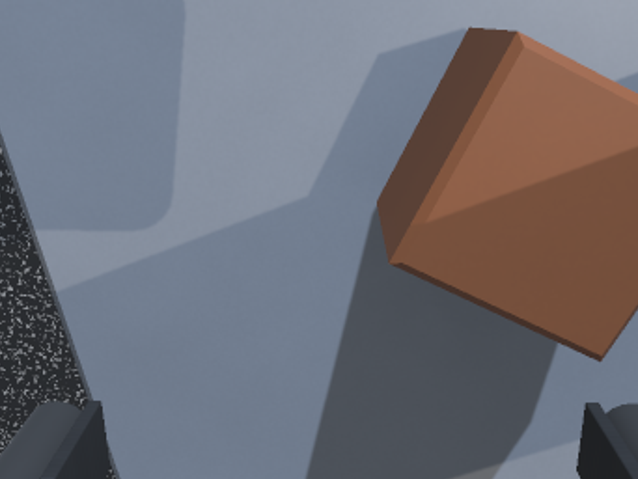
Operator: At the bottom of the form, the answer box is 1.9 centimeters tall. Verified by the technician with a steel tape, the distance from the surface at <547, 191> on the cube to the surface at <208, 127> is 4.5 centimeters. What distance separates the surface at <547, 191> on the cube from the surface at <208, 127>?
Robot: 4.5 centimeters
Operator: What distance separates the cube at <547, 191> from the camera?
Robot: 6.2 centimeters
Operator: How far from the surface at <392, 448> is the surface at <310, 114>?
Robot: 5.3 centimeters
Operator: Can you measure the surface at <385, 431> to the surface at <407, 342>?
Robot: 1.6 centimeters
